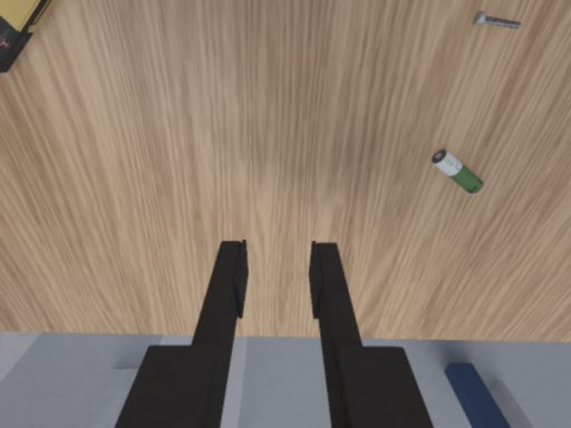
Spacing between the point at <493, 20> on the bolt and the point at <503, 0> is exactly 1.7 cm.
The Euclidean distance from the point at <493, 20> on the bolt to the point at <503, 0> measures 1.7 cm.
